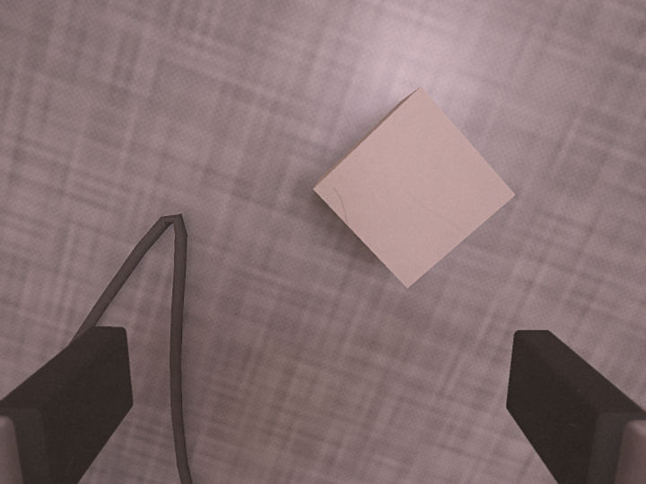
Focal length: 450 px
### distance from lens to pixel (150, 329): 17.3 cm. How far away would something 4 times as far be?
69.2 cm

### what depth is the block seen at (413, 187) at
12.1 cm

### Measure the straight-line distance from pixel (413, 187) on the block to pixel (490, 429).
11.3 cm

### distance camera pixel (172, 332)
16.8 cm

